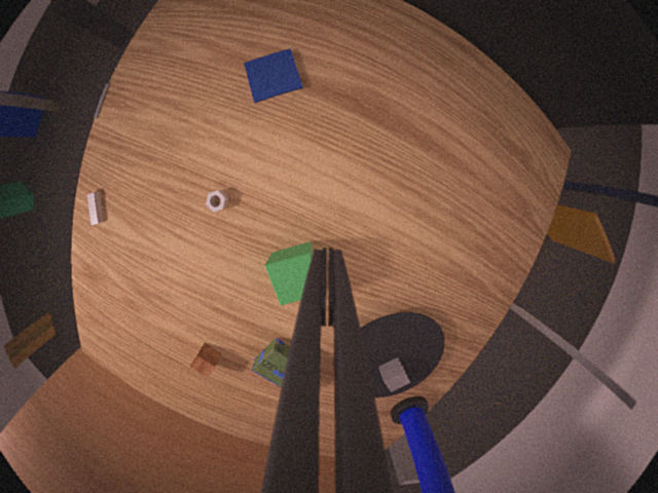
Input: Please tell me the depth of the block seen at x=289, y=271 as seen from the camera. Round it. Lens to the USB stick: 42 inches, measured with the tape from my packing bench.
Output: About 11 inches.
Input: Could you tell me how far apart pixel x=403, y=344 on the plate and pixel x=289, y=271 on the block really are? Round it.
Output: About 10 inches.
